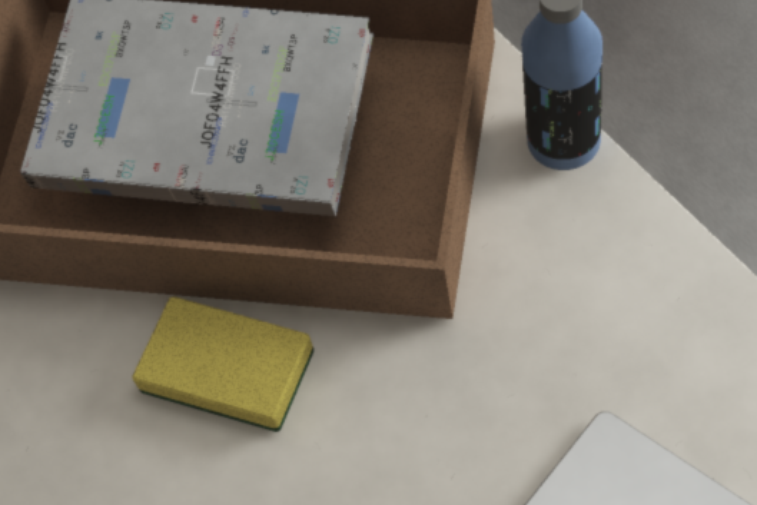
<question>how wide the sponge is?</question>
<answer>For the sponge, the width is 0.077 m.</answer>
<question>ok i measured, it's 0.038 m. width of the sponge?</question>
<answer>The sponge measures 0.038 m across.</answer>
